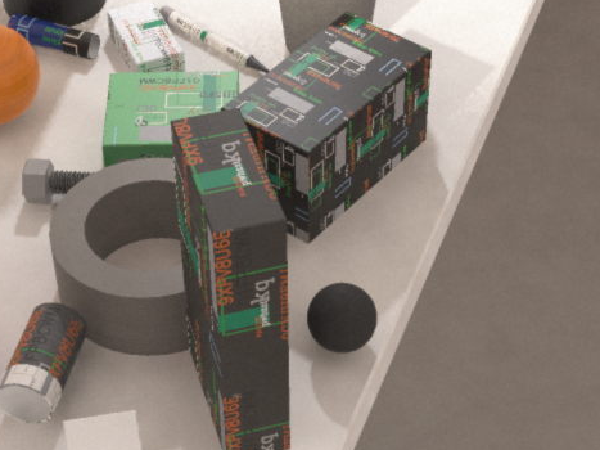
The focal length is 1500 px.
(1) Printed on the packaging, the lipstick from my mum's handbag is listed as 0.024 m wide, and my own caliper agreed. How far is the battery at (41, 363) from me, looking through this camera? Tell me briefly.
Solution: About 0.808 m.
